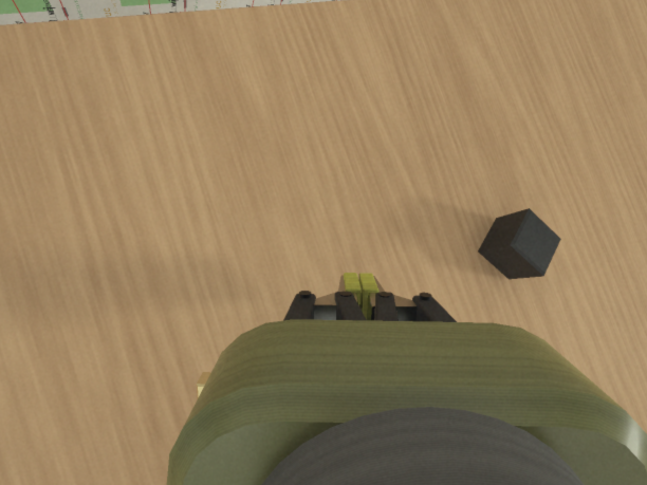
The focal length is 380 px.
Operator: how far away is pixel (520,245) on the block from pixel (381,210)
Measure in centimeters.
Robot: 7.7
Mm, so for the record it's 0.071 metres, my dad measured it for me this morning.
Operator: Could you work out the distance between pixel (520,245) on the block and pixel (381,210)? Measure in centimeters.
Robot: 7.1
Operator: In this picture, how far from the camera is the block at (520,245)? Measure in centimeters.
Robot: 18.9
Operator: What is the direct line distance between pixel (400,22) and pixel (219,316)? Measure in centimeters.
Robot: 19.1
